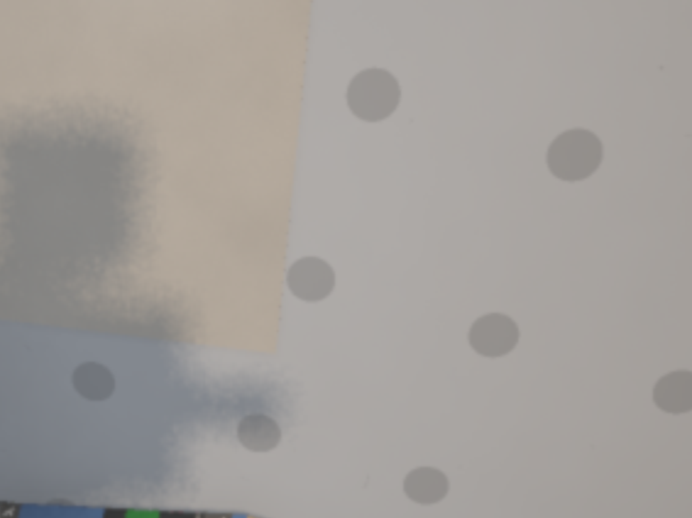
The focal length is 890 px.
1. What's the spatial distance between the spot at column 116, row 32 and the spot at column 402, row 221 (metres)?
My estimate is 0.096 m.
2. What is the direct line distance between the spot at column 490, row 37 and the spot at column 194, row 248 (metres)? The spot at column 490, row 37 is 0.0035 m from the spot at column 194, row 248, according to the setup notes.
That 0.0035 m doesn't fit this picture. I'd estimate 0.1 m.
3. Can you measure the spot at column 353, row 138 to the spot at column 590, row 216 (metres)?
Straight line: 0.069 m.
